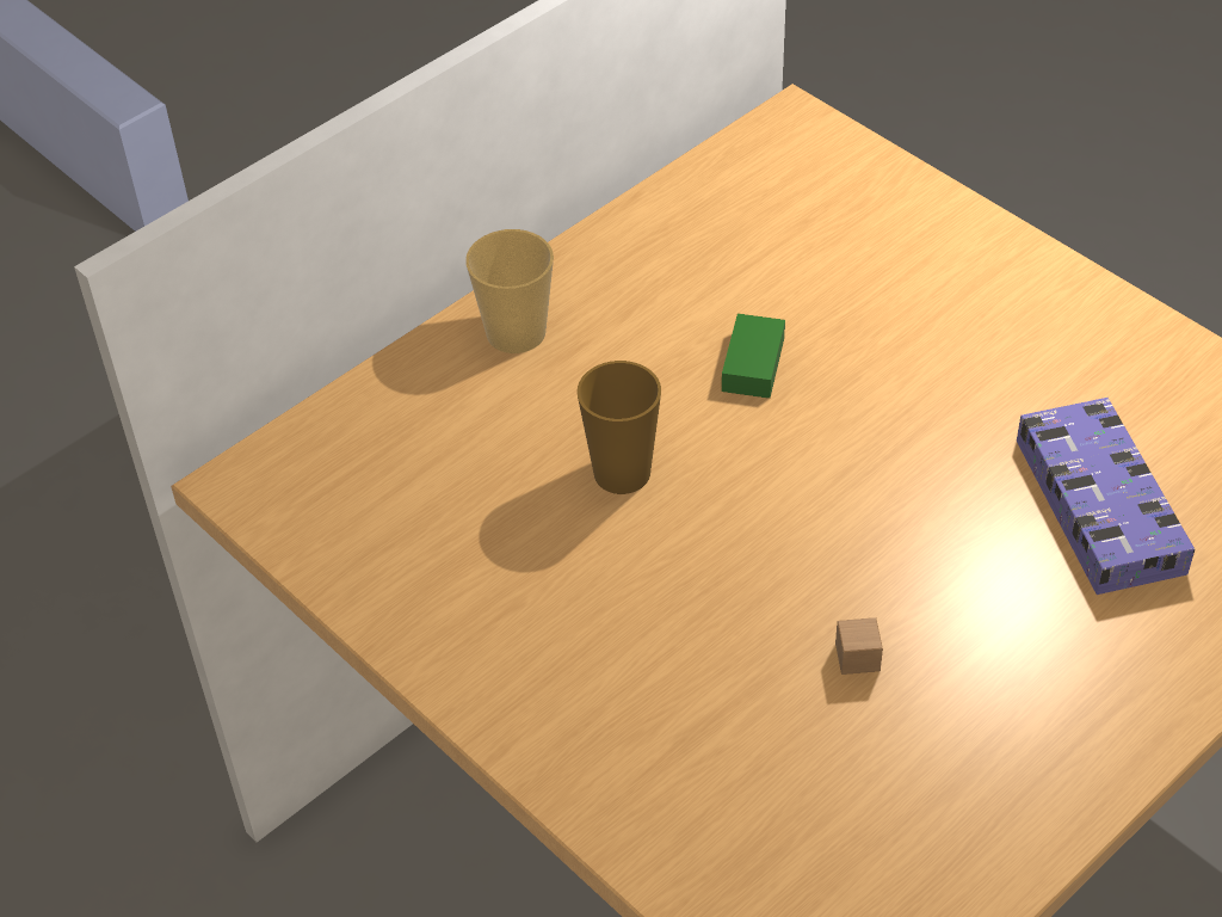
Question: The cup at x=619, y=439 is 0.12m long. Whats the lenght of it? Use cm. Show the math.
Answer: Actual span ≈ 12.0 cm (as stated)
So the length is 12.0 cm.
